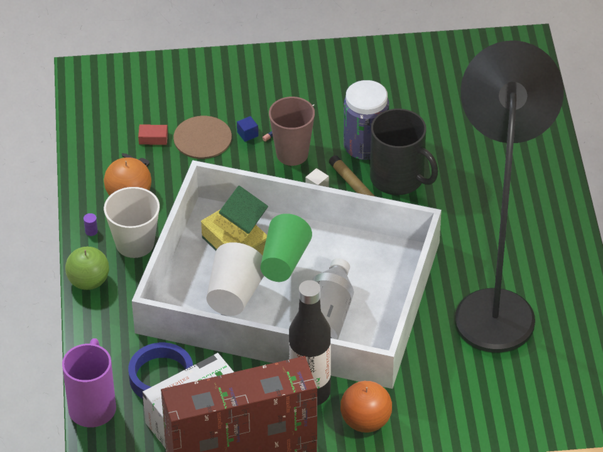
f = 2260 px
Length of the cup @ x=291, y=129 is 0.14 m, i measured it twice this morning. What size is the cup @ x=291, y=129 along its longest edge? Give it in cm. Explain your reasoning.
Actual size = 14.0 cm (your figure)
So the length is 14.0 cm.
